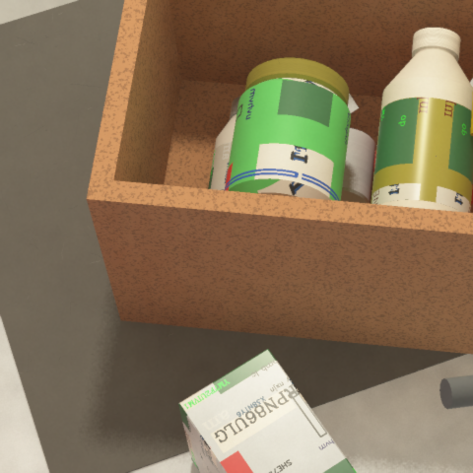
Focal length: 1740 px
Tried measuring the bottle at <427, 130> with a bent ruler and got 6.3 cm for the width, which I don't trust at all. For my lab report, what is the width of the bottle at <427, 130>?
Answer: 5.5 cm.
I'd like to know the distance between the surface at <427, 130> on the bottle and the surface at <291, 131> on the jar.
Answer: 8.2 cm.
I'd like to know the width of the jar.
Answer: 7 cm.
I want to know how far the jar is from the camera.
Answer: 104.2 cm.
